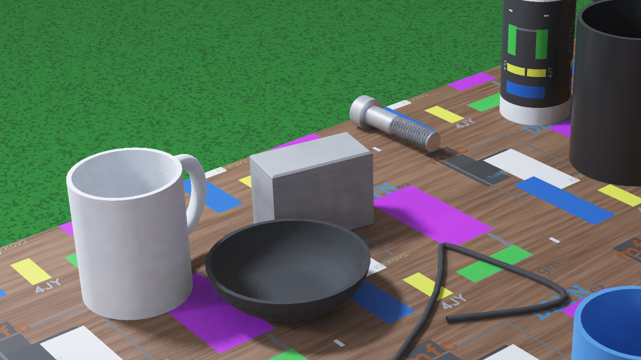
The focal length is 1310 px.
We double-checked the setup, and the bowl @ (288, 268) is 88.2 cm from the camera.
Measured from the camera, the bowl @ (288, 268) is 88.2 cm away.
